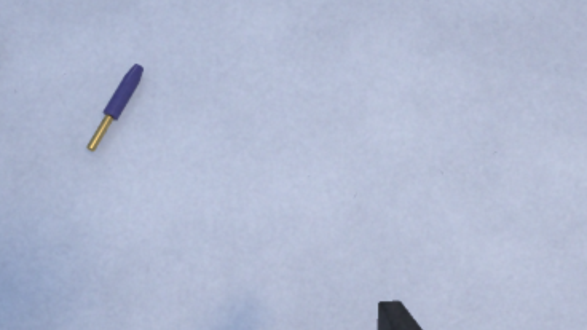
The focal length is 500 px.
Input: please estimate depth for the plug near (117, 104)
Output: ~21.7 cm.
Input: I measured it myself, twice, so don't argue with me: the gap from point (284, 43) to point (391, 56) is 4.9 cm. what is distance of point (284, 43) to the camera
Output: ~23.6 cm.
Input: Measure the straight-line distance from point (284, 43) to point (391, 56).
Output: 4.9 cm.
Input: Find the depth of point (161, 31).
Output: ~23.9 cm.
